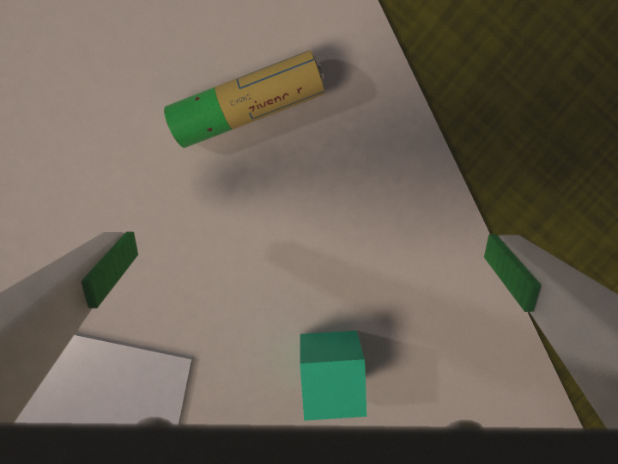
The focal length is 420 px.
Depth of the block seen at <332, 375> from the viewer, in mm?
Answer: Approximately 142 mm.
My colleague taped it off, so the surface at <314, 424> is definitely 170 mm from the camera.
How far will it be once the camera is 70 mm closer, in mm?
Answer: Going by the figure you gave, it's 100 mm.
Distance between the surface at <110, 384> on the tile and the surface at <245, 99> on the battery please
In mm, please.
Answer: It comes to 119 mm.
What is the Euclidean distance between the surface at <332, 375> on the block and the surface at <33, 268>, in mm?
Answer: Straight line: 115 mm.
